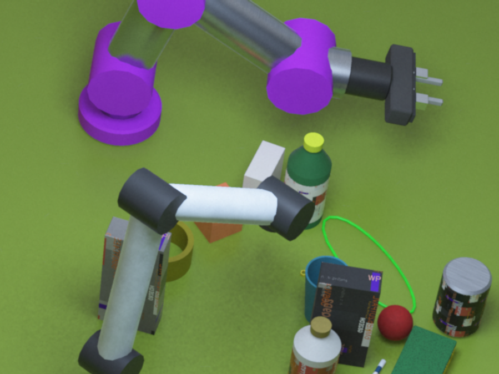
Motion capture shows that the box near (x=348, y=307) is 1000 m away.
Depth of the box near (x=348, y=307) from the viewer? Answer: About 3.45 m, going by the photo. Is 1000 m a typo?
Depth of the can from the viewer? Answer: 3.53 m
